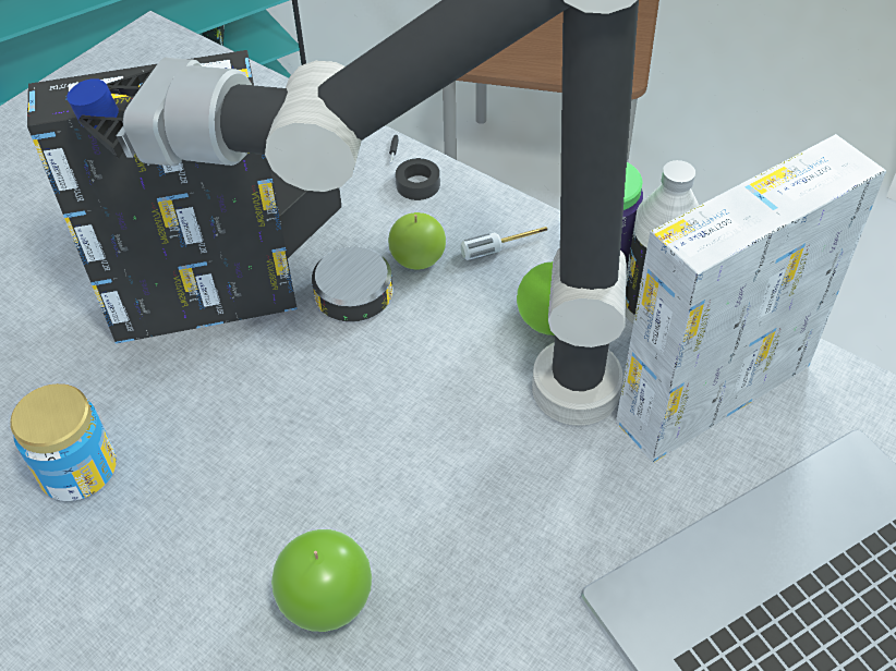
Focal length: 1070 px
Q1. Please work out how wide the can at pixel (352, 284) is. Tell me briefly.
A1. Probably around 84 mm.

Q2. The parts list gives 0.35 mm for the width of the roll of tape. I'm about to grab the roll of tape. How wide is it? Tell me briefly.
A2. 0.35 mm can't be right. It looks like about 51 mm.

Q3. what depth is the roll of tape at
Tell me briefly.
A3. 1239 mm.

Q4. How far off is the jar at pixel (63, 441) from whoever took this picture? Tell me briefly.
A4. The camera is 930 mm from the jar at pixel (63, 441).

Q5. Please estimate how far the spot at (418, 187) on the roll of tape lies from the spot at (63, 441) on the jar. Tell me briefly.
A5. Approximately 500 mm.

